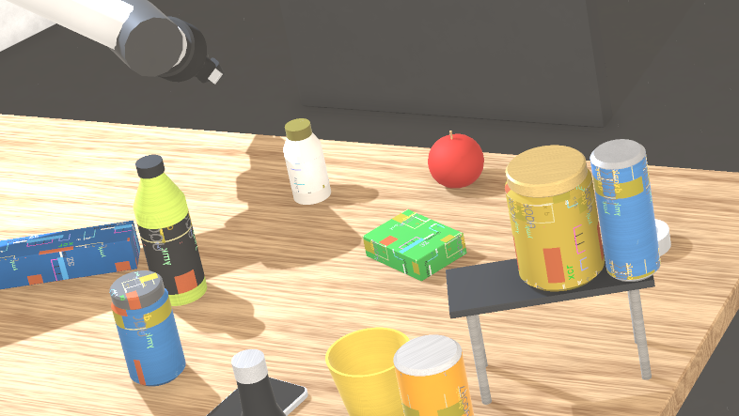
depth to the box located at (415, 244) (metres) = 2.74
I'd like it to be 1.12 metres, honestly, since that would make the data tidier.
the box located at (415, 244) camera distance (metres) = 2.74
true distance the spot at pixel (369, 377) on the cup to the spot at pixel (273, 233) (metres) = 0.46
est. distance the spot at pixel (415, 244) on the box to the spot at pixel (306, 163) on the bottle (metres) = 0.21
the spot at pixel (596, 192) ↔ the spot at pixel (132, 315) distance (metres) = 0.51
